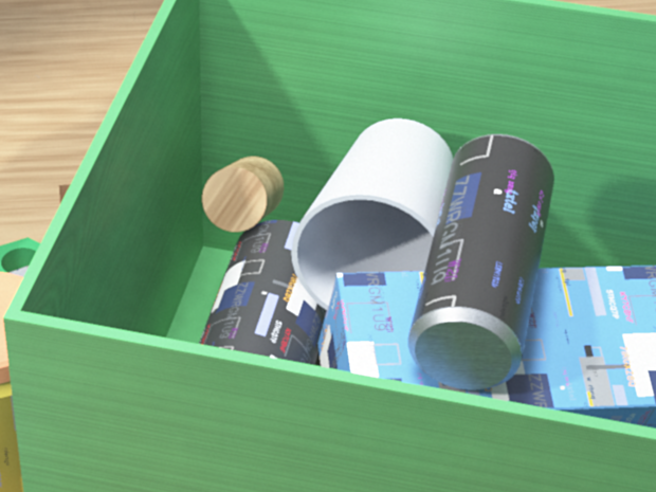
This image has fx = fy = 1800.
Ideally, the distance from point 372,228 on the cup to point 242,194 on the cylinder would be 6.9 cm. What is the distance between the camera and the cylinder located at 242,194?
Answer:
96.8 cm
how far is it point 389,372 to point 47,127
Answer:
44.8 cm
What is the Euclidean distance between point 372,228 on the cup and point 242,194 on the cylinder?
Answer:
7.9 cm
